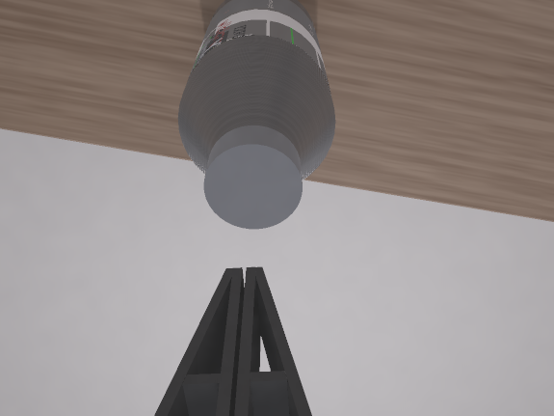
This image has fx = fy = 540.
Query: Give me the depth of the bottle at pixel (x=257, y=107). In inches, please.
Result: 6.8
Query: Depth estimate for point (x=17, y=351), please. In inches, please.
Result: 62.8
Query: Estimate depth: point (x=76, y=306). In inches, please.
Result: 58.9
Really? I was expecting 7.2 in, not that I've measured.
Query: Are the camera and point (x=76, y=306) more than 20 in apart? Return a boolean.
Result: True
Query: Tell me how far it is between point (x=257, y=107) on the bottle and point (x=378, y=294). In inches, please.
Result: 53.8
